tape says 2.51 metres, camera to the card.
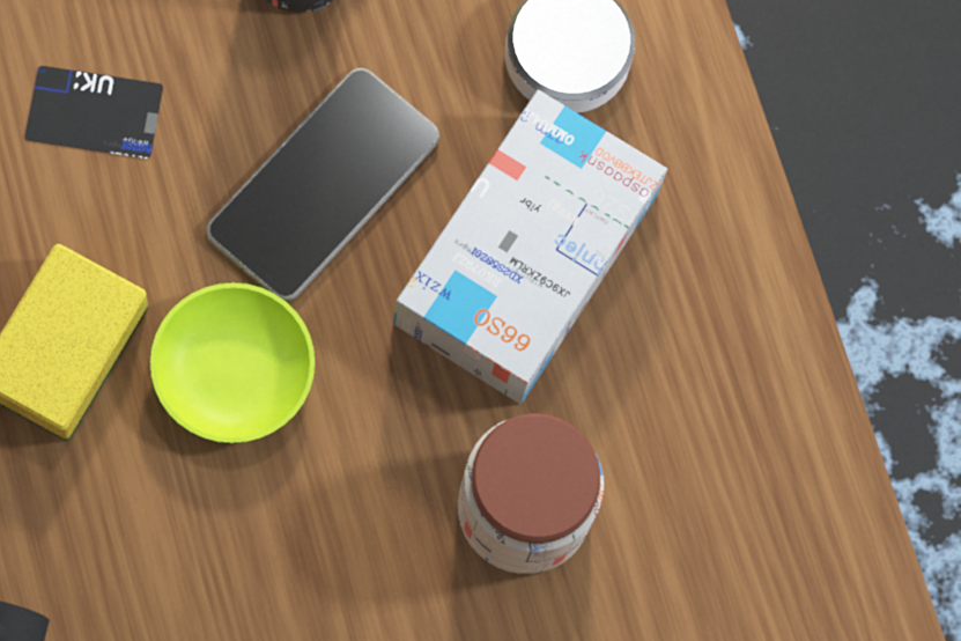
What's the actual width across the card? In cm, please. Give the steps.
Depth ≈ 251.0 cm (your figure)
Edge pixels: (88, 149), (99, 74)
Size in the image = √((99 - 88)² + (149 - 74)²) = 76 px
Focal length ≈ 2990 px
Actual size = depth × size in the image / focal length = 251.0 × 76 / 2990 = 6.4 cm
